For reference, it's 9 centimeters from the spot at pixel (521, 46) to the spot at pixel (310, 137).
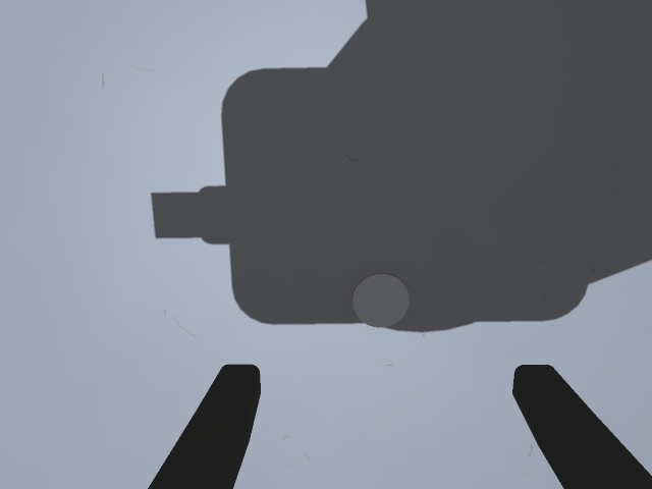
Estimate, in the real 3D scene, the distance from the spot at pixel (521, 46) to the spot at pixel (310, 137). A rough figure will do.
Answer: 9 centimeters
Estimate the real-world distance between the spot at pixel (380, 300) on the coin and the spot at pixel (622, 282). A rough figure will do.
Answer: 11 centimeters
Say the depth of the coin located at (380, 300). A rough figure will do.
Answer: 25 centimeters
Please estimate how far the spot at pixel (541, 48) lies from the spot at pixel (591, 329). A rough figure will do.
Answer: 12 centimeters
